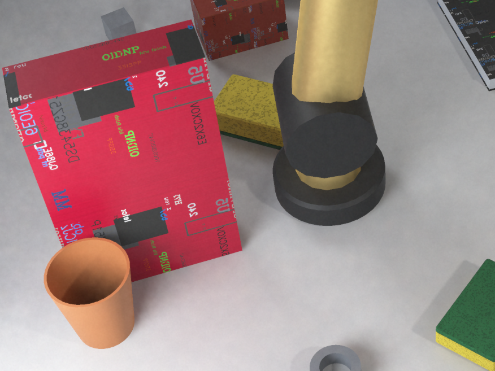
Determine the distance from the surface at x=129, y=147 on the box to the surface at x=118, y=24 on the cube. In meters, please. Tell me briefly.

Close to 0.438 m.

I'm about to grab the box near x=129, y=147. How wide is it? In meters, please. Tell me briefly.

Close to 0.184 m.

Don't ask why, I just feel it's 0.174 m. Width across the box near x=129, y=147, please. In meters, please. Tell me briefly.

Roughly 0.184 m.

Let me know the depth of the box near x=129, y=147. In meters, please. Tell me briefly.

Its depth is about 1.072 m.

